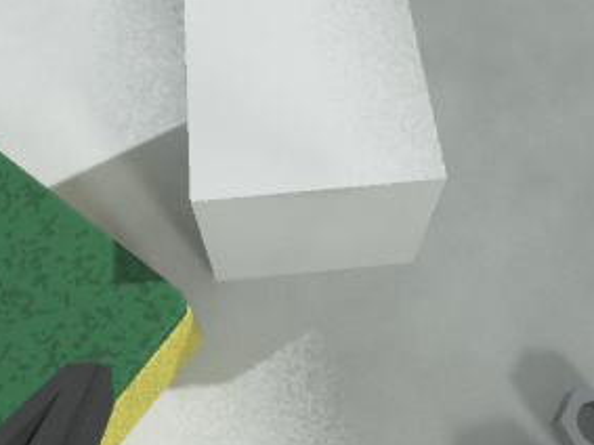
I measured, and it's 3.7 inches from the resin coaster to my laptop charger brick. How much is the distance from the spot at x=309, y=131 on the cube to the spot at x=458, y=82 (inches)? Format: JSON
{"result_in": 3.5}
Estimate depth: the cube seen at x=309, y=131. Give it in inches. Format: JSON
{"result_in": 6.4}
